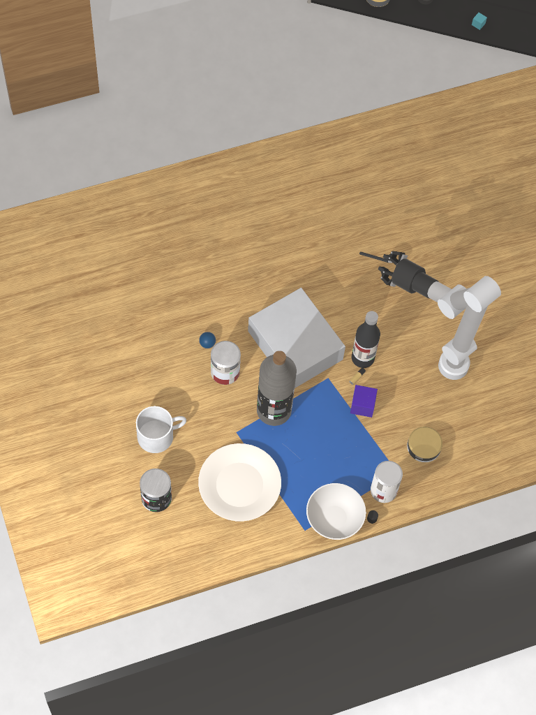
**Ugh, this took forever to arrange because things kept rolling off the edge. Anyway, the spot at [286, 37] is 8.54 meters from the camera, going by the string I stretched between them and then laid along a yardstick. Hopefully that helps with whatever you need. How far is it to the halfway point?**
4.27 meters

